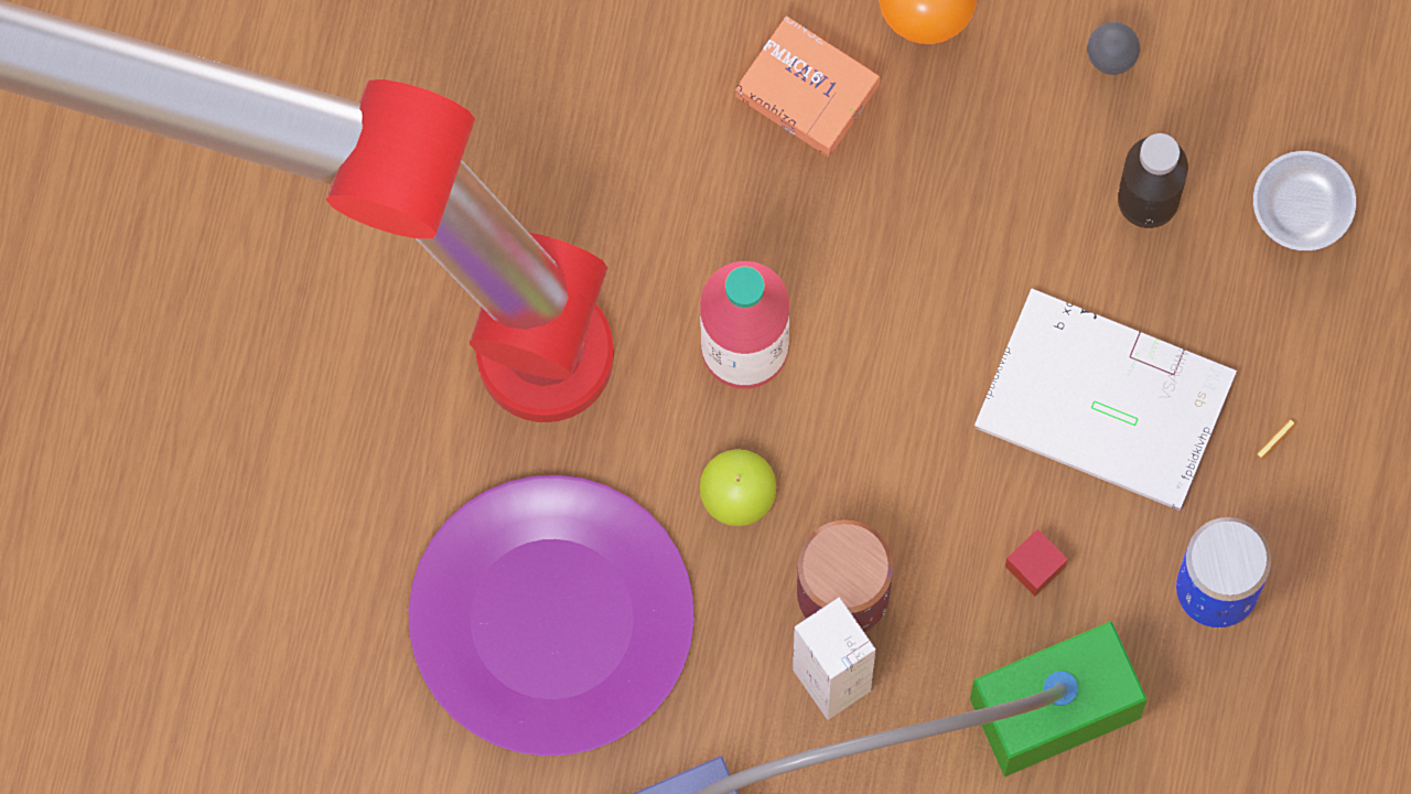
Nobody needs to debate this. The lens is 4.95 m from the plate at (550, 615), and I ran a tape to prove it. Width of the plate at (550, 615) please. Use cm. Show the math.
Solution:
Depth ~ 495.0 cm (as stated)
Edge pixels: (409, 615), (692, 615)
Size in the image = 692 - 409 = 283 px
Focal length ~ 6260 px
Real size = depth * size in the image / focal length = 495.0 * 283 / 6260 = 22.4 cm
